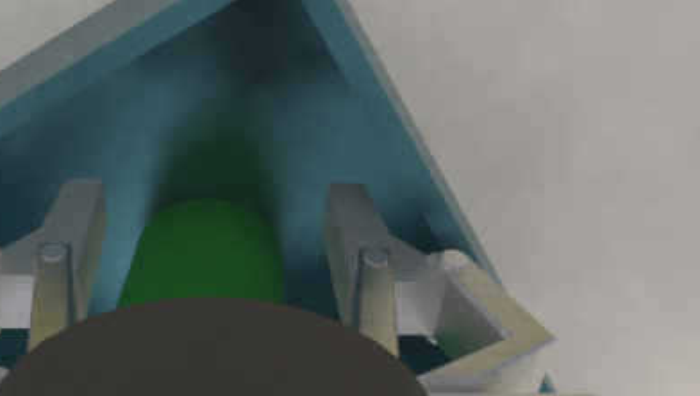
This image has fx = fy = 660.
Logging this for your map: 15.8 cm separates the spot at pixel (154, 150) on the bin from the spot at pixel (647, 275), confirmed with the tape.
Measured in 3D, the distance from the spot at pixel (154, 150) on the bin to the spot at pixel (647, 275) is 15.8 cm.
